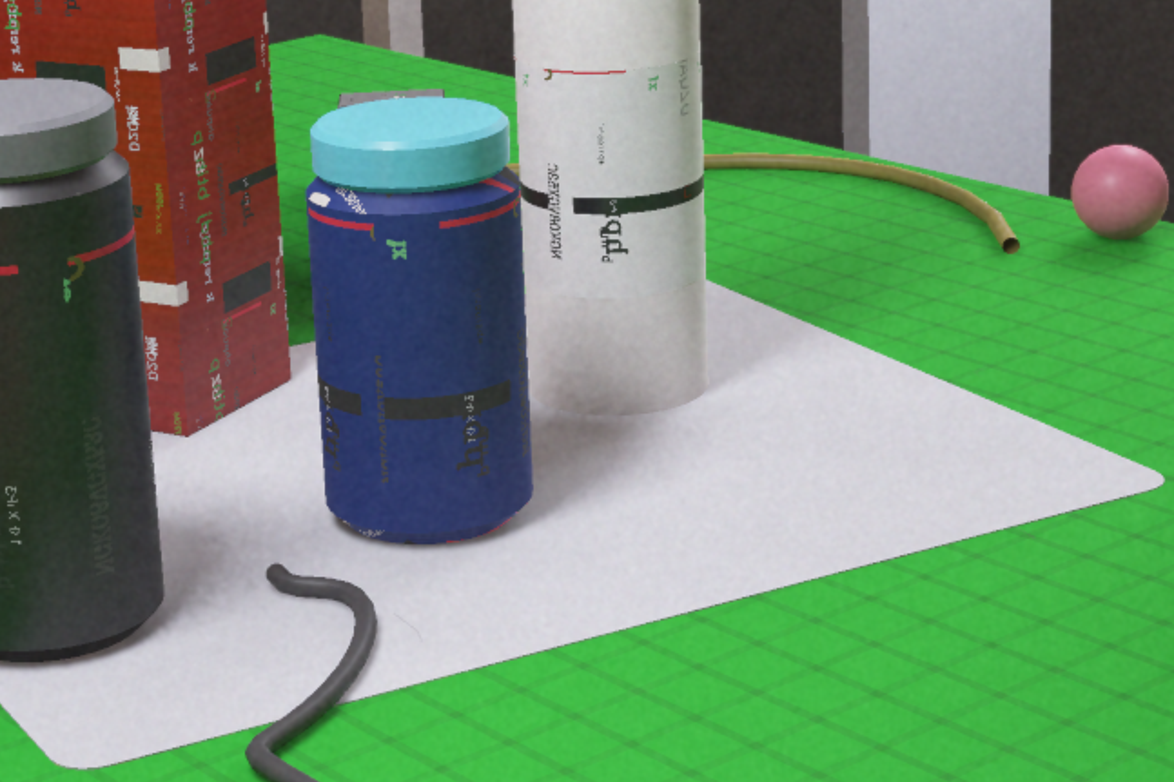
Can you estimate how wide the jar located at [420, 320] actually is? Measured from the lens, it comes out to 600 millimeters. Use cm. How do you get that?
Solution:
Distance = 60.0 cm, as given
Endpoints: (315, 325), (525, 316)
Size in pixels = √((525 - 315)² + (325 - 316)²) = 210 px
Focal length ≈ 2810 px
Actual size = distance · size in pixels / focal length = 60.0 · 210 / 2810 = 4.5 cm
